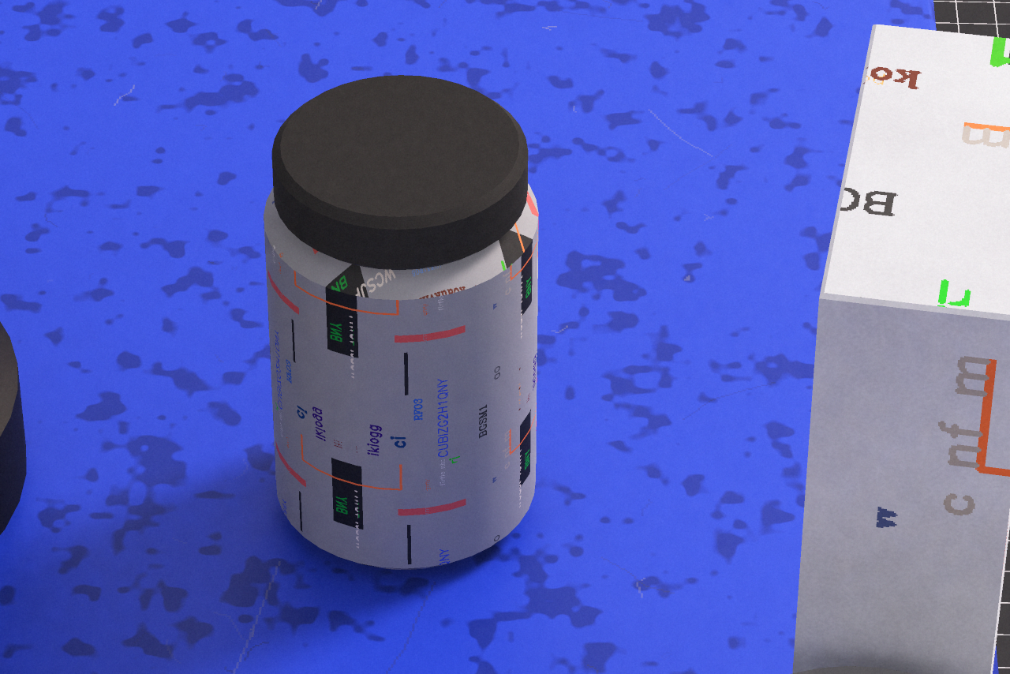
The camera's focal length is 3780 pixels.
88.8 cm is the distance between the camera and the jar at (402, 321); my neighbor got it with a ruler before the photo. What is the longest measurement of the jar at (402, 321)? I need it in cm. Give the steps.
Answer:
Distance from the camera ≈ 88.8 cm, as given
Edge pixels: (401, 75), (401, 569)
Span in the image = 569 − 75 = 494 px
Physical span = distance from the camera × span in the image / focal length = 88.8 × 494 / 3780 = 11.6 cm
